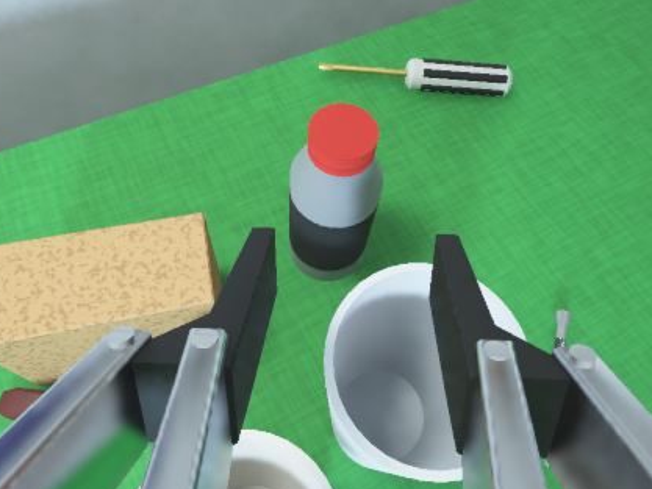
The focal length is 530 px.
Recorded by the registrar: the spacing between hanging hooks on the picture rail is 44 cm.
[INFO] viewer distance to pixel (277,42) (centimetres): 73.2
